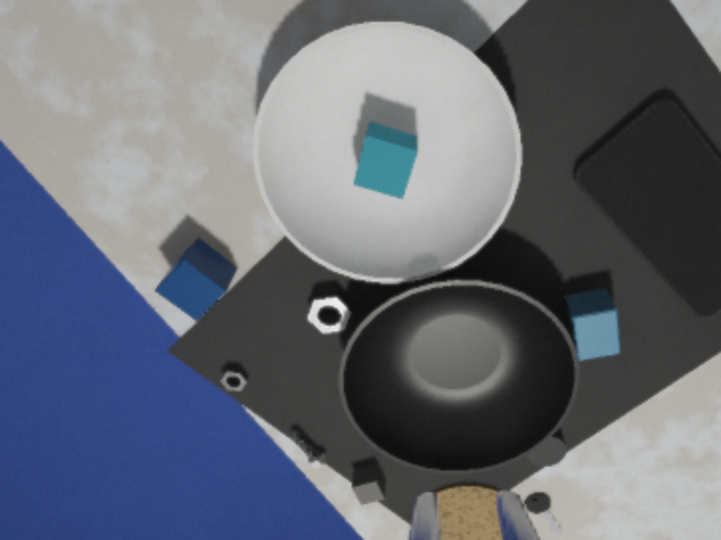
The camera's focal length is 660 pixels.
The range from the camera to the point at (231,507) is 189.2 cm.
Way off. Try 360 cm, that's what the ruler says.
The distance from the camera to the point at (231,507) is 360 cm.
